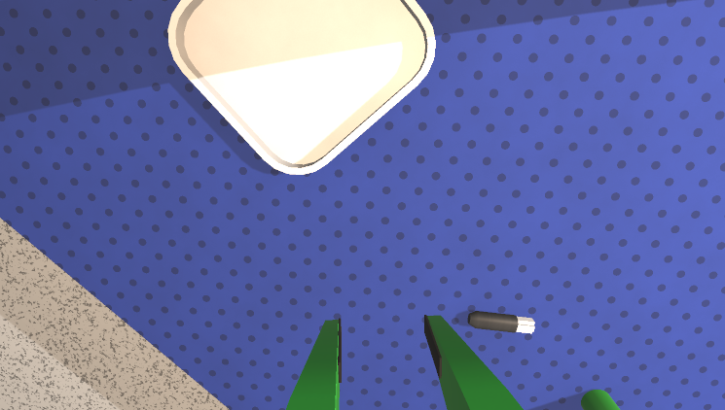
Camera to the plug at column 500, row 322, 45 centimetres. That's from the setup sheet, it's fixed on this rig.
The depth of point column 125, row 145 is 42 centimetres.
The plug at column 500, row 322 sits 45 centimetres from the camera.
